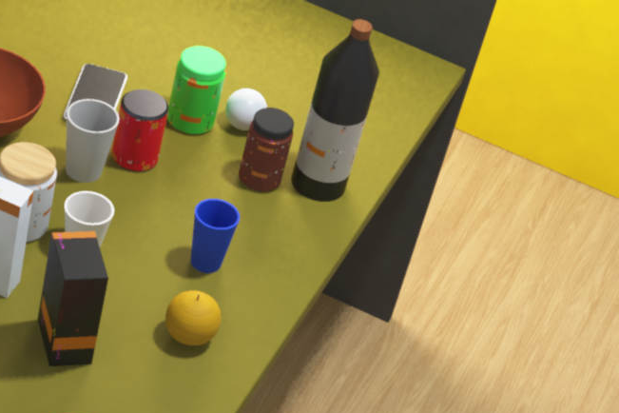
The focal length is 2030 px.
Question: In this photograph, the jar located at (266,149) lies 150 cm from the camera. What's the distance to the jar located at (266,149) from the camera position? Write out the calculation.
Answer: Depth = 150.0 cm, as given
There's nothing to calculate: the depth is 150.0 cm.
